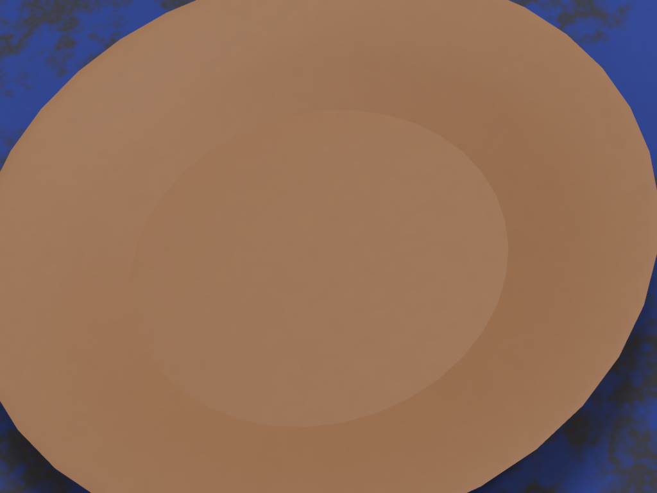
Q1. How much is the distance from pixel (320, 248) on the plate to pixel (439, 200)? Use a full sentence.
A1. The straight-line distance between pixel (320, 248) on the plate and pixel (439, 200) is 35 mm.

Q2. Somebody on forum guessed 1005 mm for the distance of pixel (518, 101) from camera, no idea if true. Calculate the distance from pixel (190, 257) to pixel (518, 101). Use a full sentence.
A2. The direct distance between pixel (190, 257) and pixel (518, 101) works out to 99 mm.

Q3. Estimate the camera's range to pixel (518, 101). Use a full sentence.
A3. In camera coordinates, pixel (518, 101) has a depth of 480 mm.

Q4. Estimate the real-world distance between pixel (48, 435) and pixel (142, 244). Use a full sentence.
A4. From pixel (48, 435) to pixel (142, 244) it is 71 mm.

